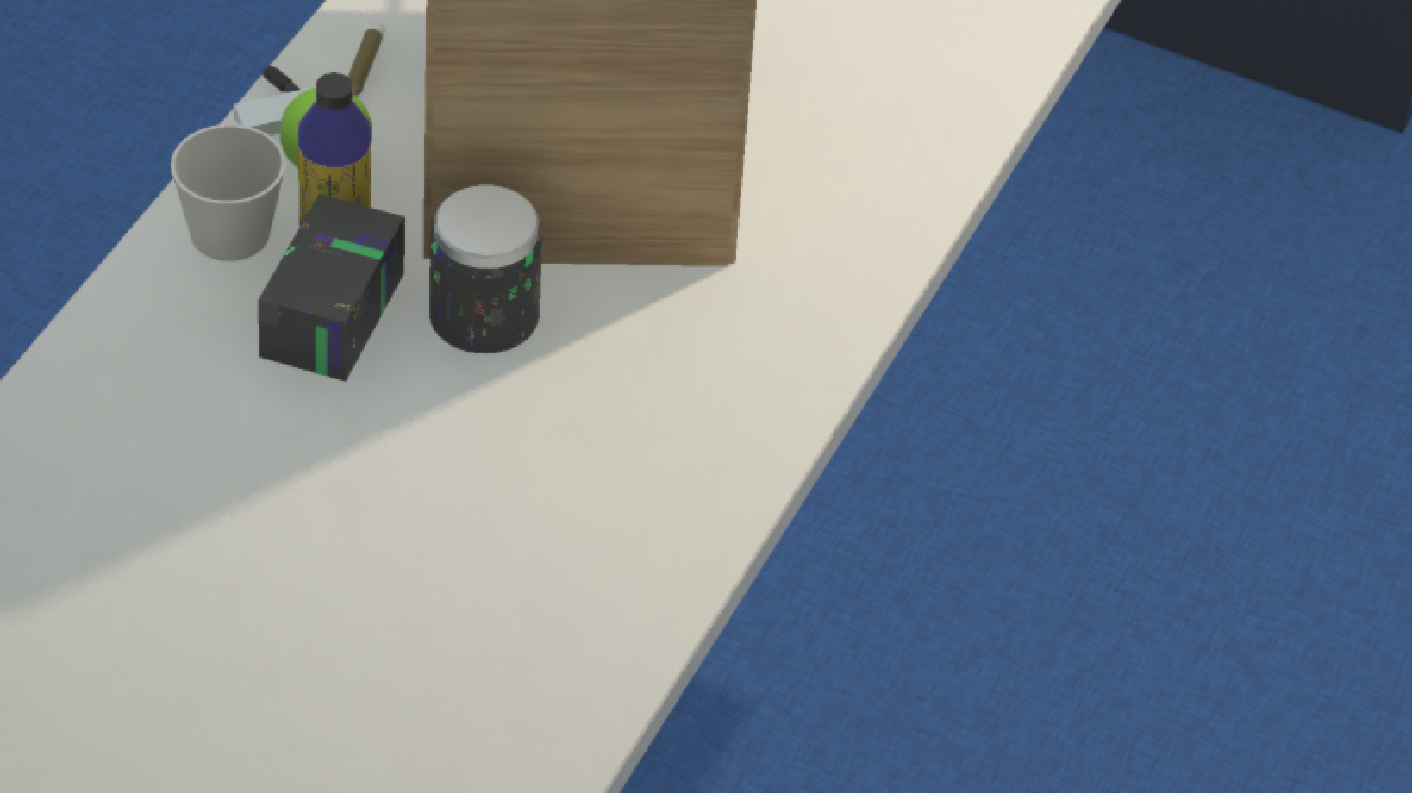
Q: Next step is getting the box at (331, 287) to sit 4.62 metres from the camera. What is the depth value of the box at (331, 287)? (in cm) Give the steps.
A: Actual span ≈ 9.1 cm
Edges: (281, 259), (381, 314)
Span in the image = √((381 - 281)² + (314 - 259)²) = 114 px
Focal length ≈ 4230 px
Depth = focal length × actual span / span in the image = 4230 × 9.1 / 114 = 337.7 cm
